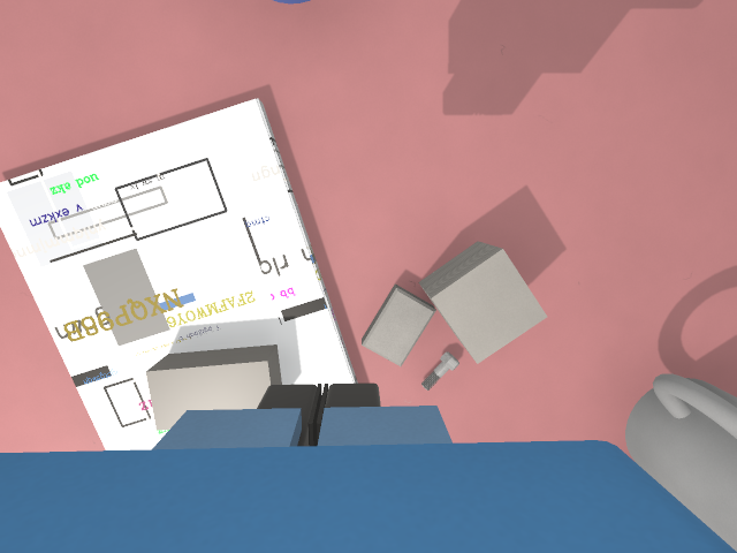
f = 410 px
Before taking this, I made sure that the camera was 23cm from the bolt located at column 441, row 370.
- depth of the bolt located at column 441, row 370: 23cm
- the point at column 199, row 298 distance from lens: 22cm
